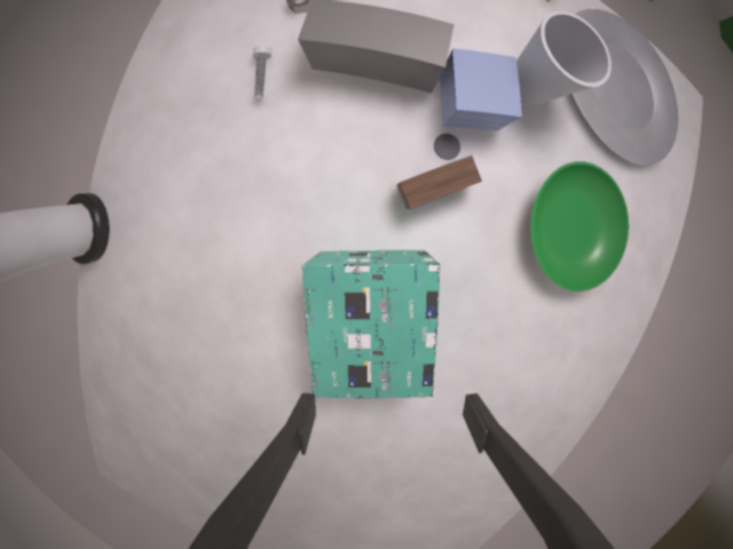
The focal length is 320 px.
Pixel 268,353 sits 32.1 cm from the camera.
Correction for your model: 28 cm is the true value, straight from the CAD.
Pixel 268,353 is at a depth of 28 cm.
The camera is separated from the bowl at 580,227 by 24.3 cm.
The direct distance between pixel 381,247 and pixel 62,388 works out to 205.3 cm.
